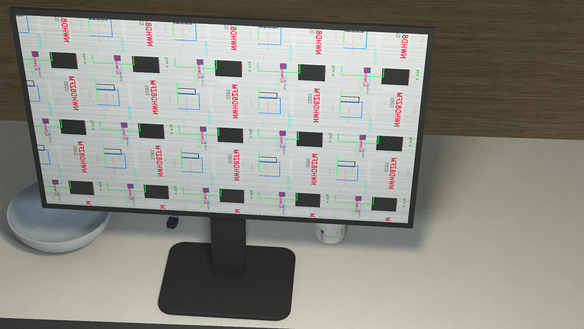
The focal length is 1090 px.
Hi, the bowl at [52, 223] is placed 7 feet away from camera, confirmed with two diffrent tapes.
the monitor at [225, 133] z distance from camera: 6 feet.
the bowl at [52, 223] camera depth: 7 feet.
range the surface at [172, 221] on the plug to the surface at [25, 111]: 6 feet.
